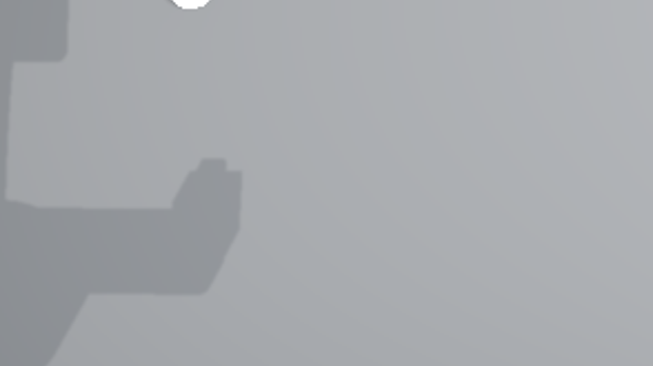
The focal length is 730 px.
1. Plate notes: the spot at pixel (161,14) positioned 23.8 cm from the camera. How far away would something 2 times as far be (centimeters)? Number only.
47.6
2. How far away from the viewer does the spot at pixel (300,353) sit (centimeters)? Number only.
32.1
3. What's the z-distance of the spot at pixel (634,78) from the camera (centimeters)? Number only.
28
